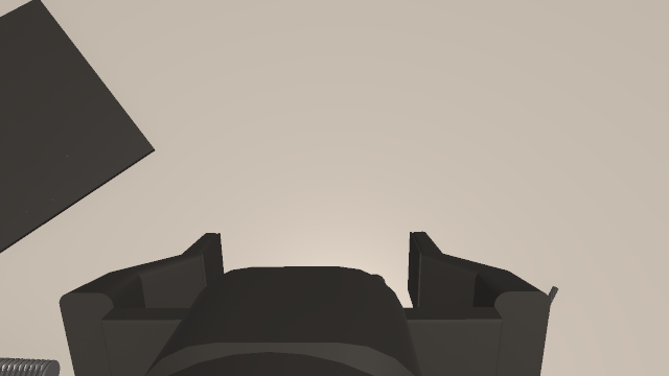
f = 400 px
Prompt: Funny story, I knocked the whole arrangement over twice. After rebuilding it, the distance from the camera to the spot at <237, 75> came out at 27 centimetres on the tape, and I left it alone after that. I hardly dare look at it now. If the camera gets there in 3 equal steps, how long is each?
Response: Going by the figure you gave, it's 9 centimetres.

